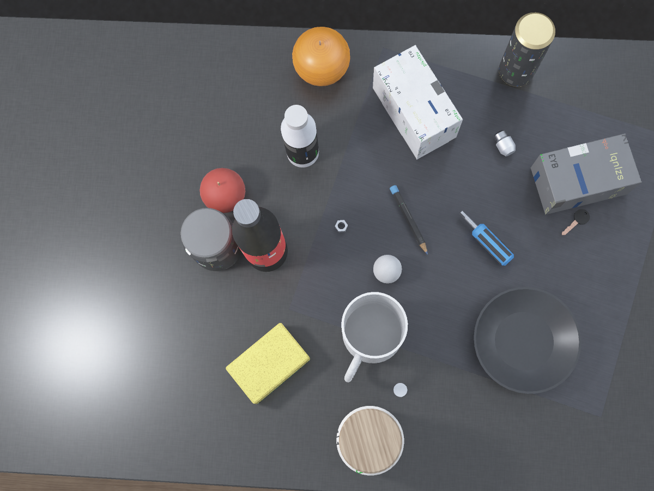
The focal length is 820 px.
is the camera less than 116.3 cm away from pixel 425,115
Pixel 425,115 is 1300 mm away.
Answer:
no
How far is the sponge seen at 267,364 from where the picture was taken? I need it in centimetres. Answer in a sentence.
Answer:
The depth is 127.5 cm.
